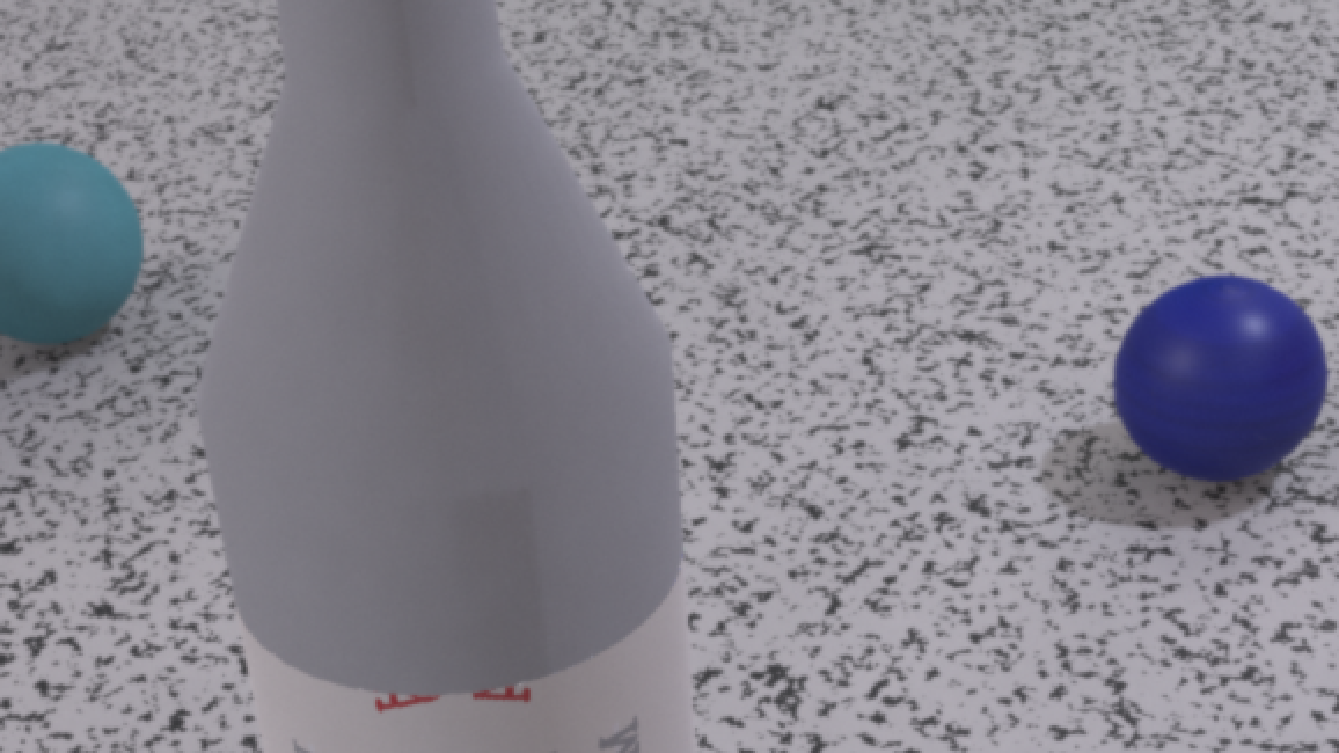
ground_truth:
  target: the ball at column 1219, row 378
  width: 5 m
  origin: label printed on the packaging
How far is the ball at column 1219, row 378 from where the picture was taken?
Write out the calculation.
5 m can't be right, so I'll go by the picture.
Physical span ≈ 5.5 cm
Opposite edges: (1113, 378), (1326, 378)
Span in pixels = 1326 − 1113 = 213 px
Focal length ≈ 2280 px
Distance from the camera = focal length × physical span ÷ span in pixels = 2280 × 5.5 ÷ 213 = 58.9 cm
